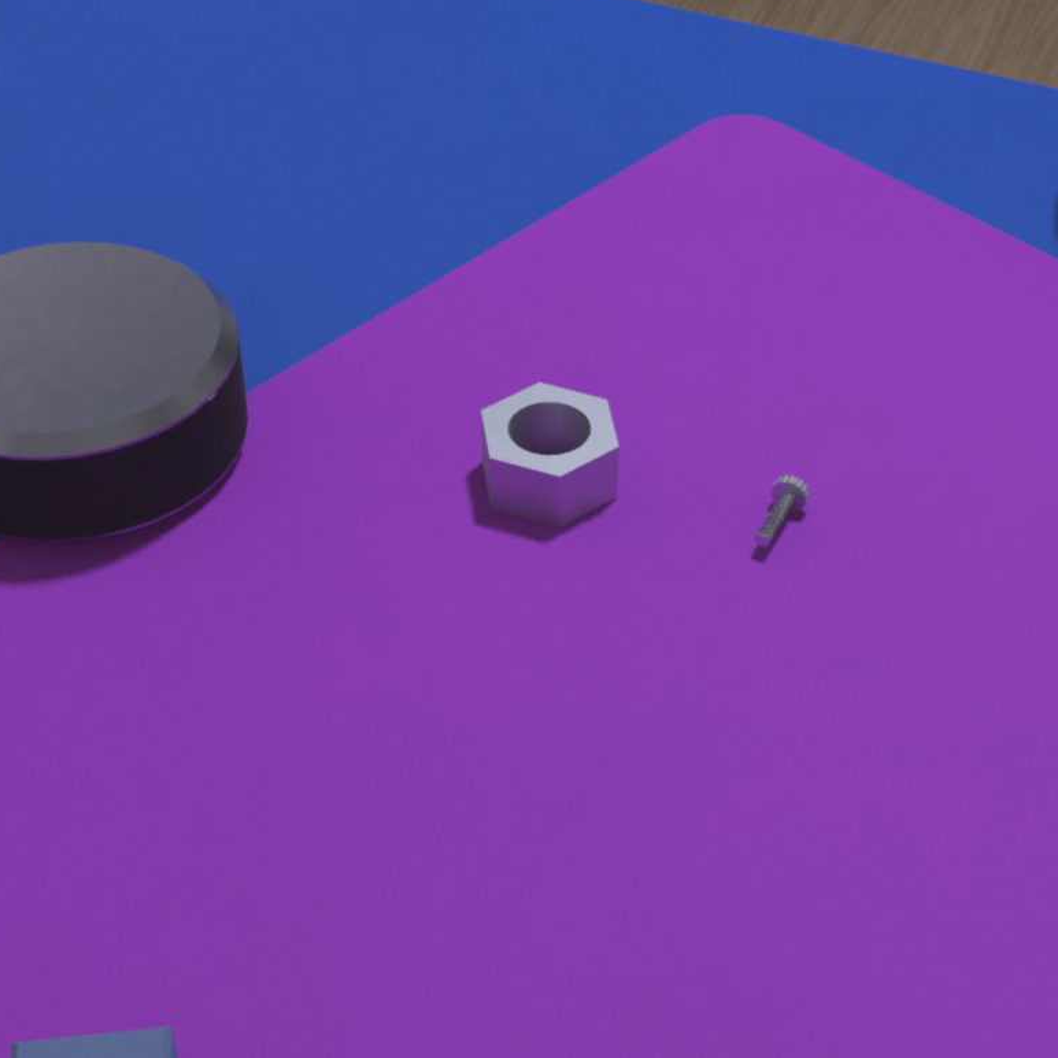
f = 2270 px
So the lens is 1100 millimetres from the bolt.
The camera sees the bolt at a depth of 1100 millimetres.
